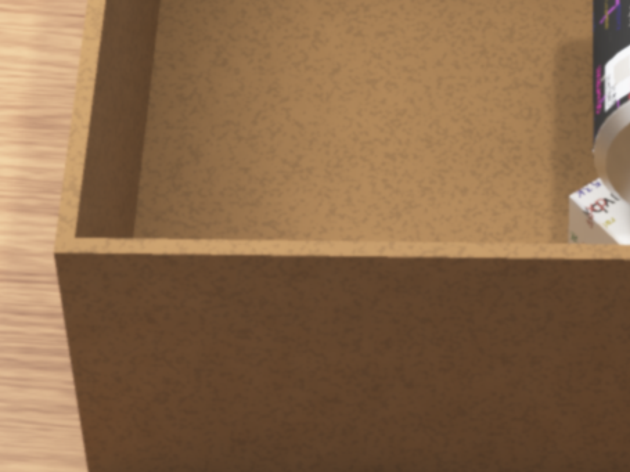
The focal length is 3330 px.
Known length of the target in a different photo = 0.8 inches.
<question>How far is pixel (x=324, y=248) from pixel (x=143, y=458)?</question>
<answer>About 4.9 inches.</answer>
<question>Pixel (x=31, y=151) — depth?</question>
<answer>About 48.3 inches.</answer>
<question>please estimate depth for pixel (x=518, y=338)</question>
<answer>About 41.7 inches.</answer>
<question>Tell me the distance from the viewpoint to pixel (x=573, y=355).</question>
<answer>About 41.9 inches.</answer>
